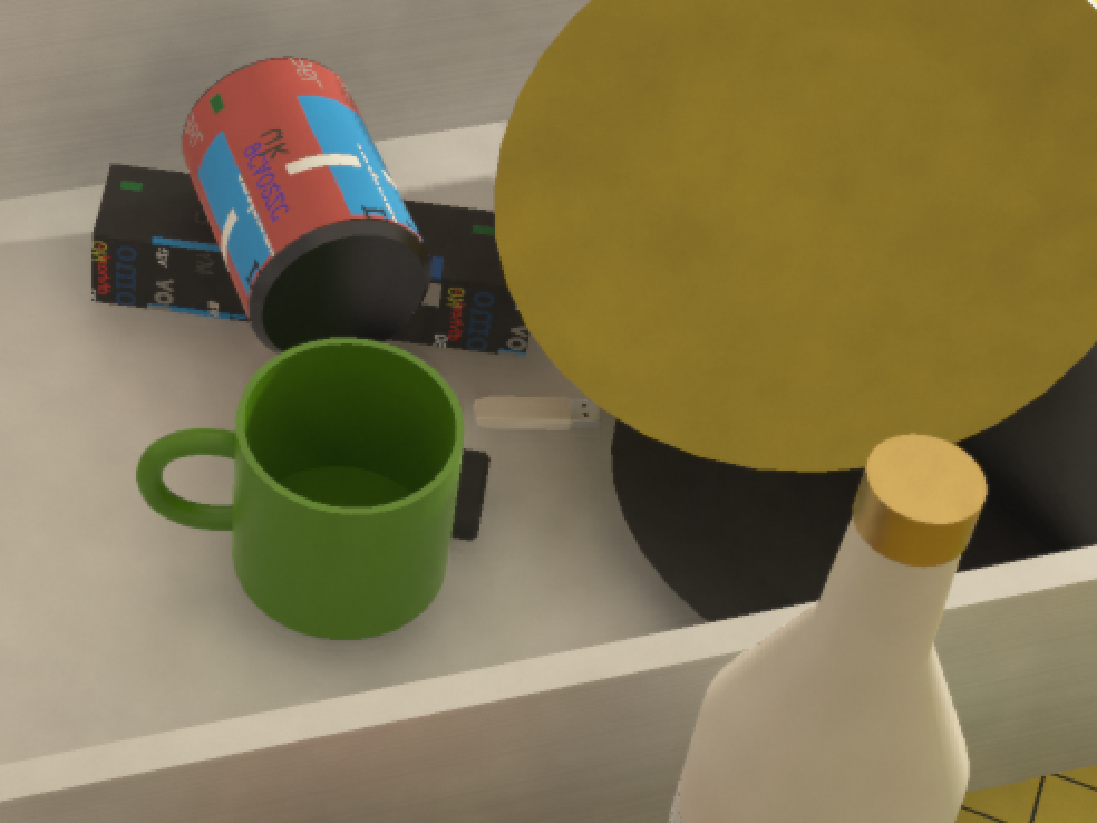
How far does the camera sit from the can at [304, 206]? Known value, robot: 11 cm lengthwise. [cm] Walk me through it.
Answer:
Actual span = 11.0 cm (given)
Edge pixels: (246, 65), (359, 337)
Span in pixels = sqrt((359 - 246)^2 + (337 - 65)^2) = 295 px
Focal length ≈ 2600 px
Distance = focal length * actual span / span in pixels = 2600 * 11.0 / 295 = 96.9 cm
